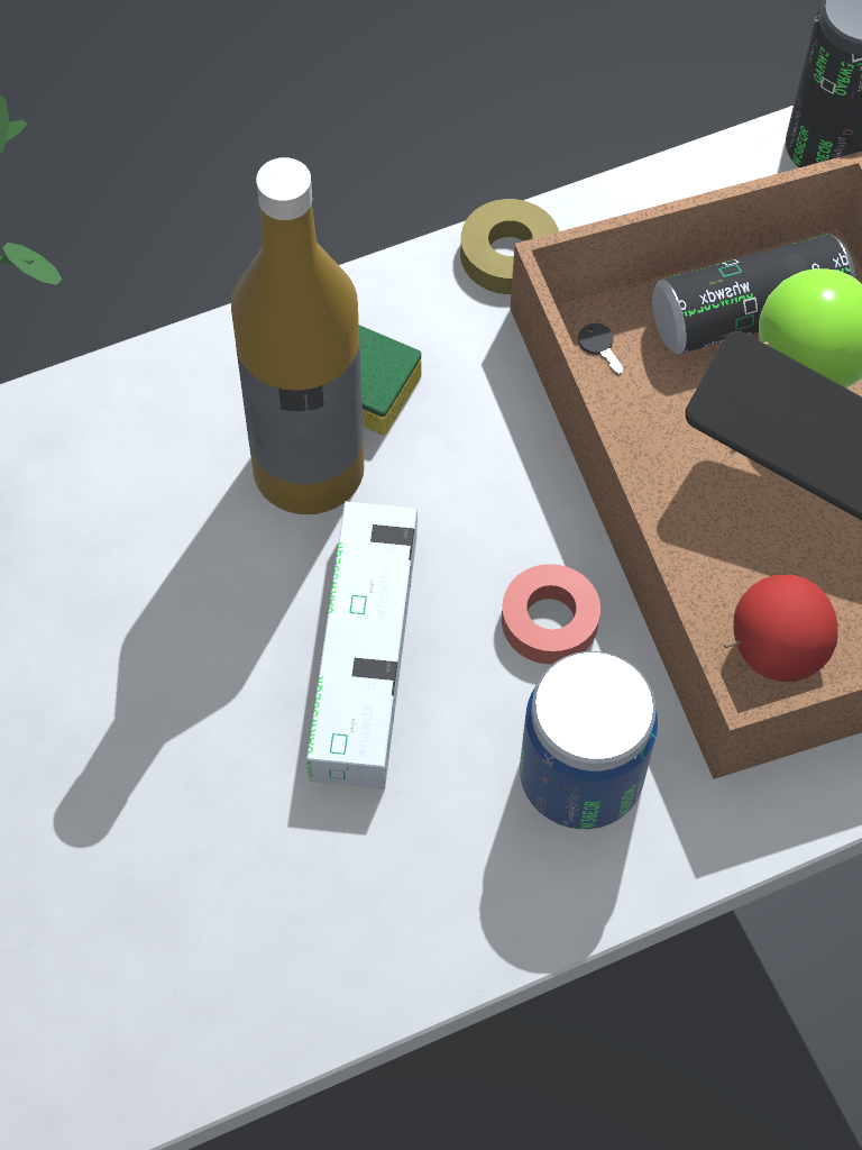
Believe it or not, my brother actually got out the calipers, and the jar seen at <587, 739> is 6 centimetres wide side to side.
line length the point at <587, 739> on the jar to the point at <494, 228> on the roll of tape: 35 centimetres
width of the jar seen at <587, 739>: 6 centimetres
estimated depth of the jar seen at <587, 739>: 92 centimetres
